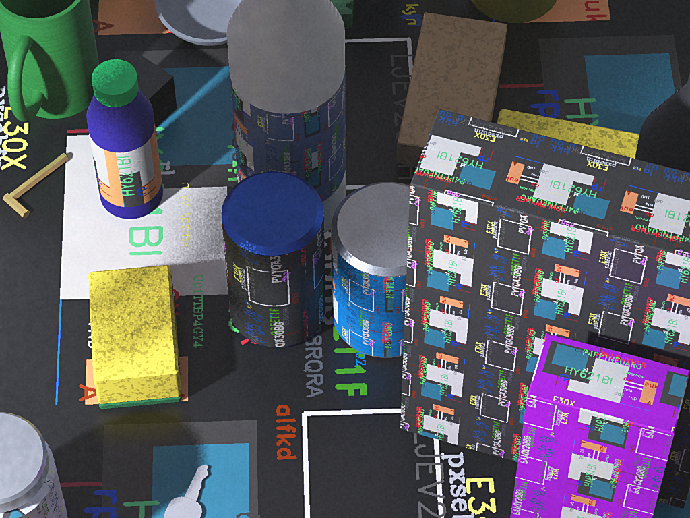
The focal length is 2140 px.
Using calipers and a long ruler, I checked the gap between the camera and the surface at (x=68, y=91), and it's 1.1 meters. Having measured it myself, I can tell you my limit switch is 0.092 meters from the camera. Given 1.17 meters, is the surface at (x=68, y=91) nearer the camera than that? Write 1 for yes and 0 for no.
1
